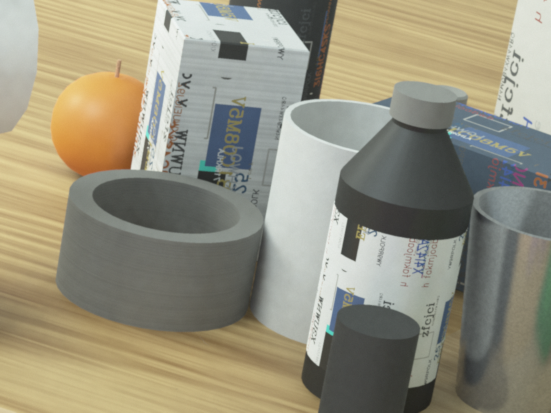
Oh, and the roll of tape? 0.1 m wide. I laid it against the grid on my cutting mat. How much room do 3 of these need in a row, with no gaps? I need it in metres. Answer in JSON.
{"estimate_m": 0.3}

